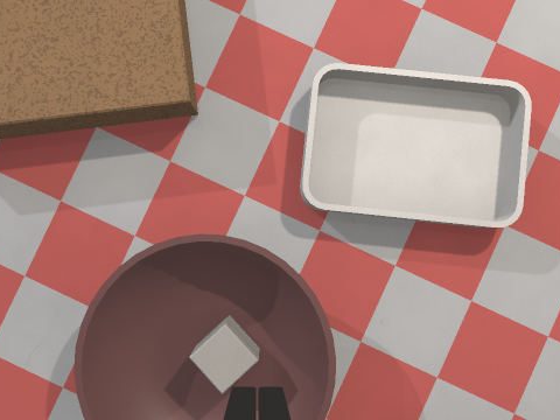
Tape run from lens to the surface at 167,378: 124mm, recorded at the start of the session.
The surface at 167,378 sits 124mm from the camera.
